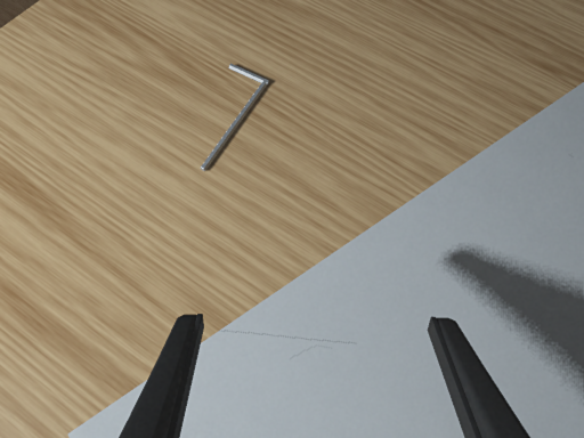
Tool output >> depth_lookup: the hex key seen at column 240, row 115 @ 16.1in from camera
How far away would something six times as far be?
96.6in.
